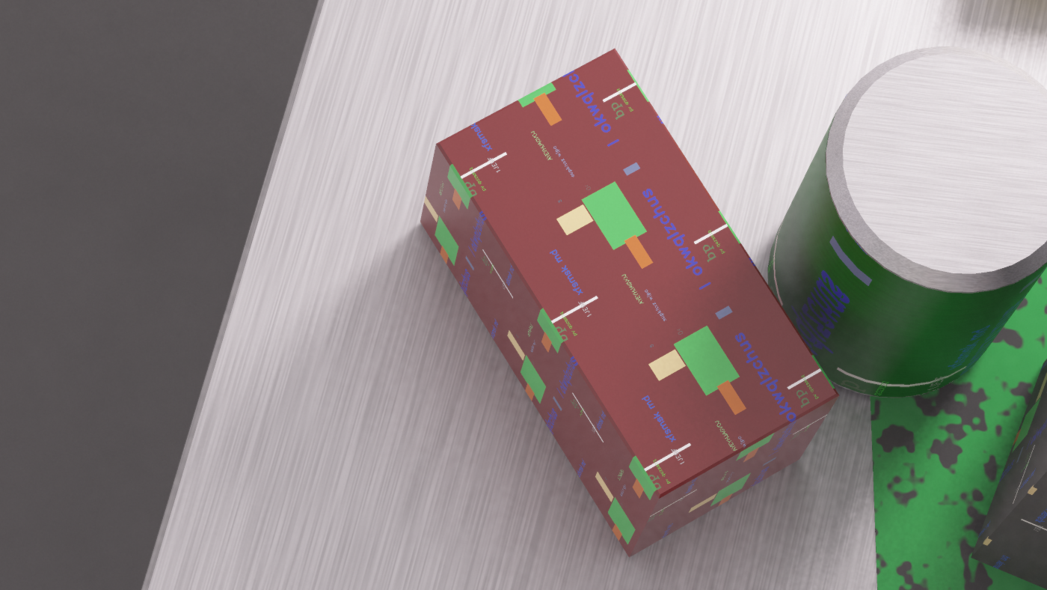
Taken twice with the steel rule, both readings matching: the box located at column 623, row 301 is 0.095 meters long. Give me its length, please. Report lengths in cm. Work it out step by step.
True size = 9.5 cm (as stated)
There's nothing to calculate: the length is 9.5 cm.
